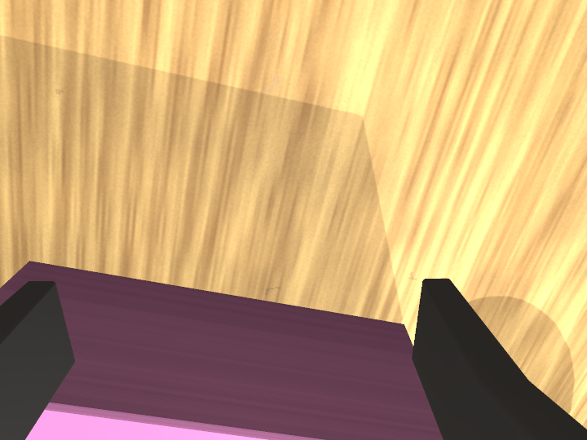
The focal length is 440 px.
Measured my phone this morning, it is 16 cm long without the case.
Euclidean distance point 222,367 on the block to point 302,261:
5 cm
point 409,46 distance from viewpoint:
13 cm
